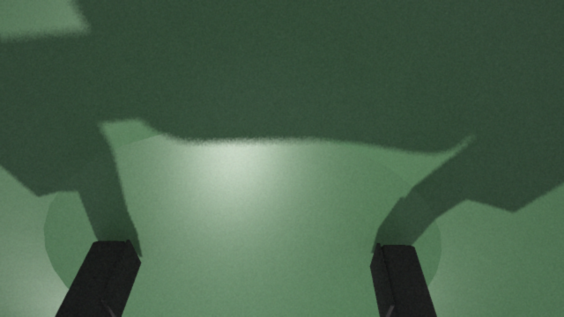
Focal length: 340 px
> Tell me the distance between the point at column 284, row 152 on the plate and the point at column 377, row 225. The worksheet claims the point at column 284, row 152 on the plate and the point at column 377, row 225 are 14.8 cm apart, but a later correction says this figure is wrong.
About 3.9 cm.
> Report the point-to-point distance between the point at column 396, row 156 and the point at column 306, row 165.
The distance is about 2.2 cm.
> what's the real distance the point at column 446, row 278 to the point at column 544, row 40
Around 8.9 cm, point to point.
